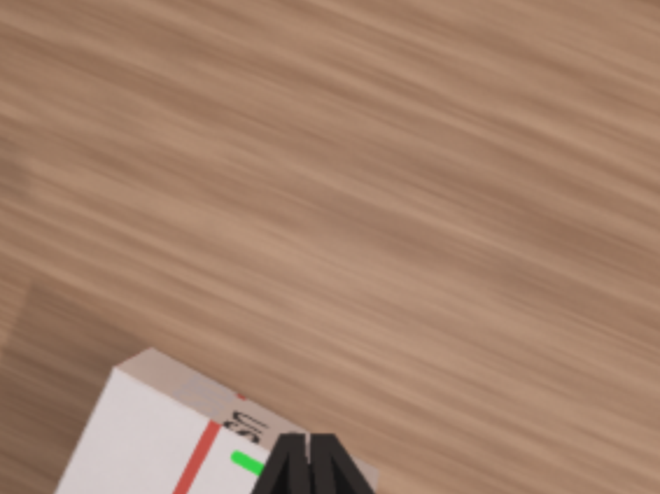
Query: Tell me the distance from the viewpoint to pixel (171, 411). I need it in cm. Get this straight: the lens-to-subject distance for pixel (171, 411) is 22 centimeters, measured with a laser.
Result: 22
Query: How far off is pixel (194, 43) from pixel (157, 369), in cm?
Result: 8.6
